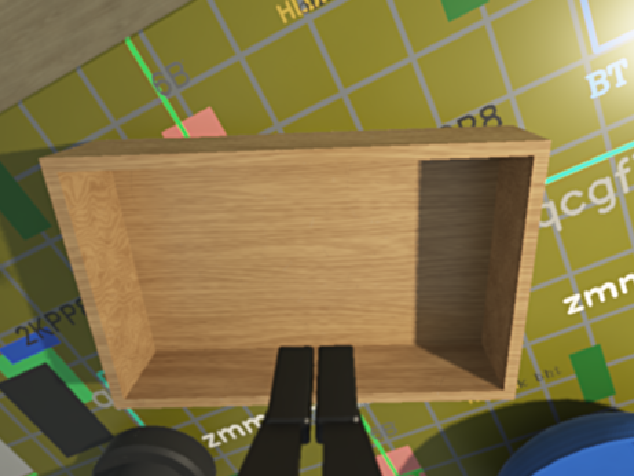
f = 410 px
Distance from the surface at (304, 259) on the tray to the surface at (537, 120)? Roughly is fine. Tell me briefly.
~16 centimeters

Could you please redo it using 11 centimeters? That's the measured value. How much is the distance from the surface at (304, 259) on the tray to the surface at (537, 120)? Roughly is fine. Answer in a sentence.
It comes to 11 centimeters.

